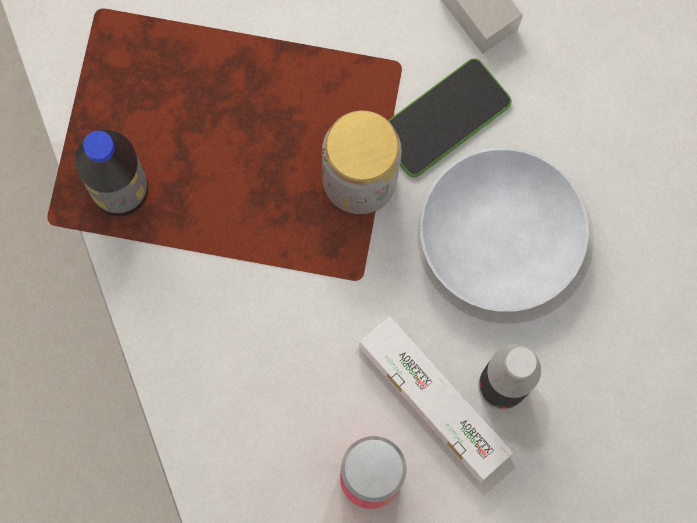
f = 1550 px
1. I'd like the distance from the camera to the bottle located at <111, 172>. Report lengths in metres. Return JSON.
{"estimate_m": 1.6}
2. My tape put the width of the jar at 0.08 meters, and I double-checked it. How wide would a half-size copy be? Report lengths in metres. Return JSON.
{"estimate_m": 0.04}
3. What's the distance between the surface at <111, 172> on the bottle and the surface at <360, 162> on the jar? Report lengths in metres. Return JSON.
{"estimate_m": 0.25}
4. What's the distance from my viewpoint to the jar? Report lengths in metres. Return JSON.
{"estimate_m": 1.59}
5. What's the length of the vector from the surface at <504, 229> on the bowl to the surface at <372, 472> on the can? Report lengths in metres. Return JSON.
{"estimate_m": 0.33}
